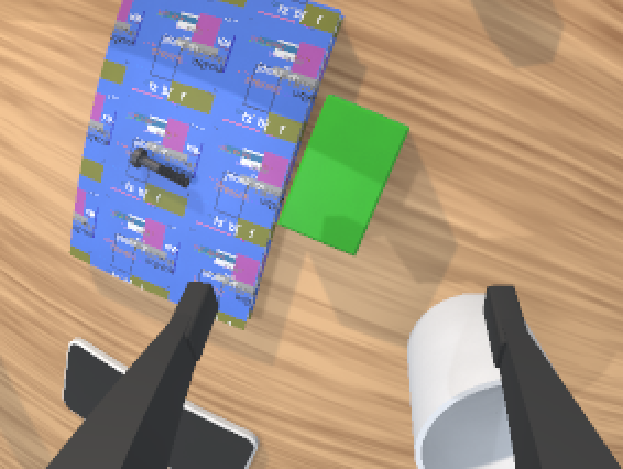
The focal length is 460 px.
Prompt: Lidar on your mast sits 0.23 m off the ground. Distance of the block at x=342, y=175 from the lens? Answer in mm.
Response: 216 mm

